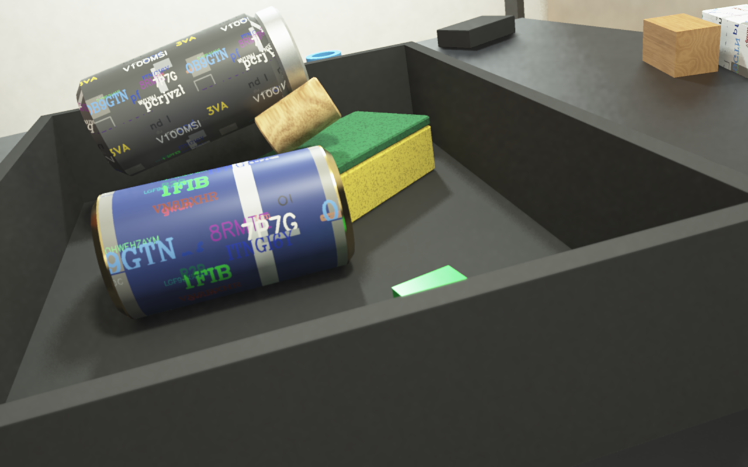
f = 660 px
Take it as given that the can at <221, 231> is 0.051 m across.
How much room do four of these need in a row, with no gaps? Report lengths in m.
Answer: That comes to 0.204 m.
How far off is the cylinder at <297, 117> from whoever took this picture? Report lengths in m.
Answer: 0.327 m from the camera.
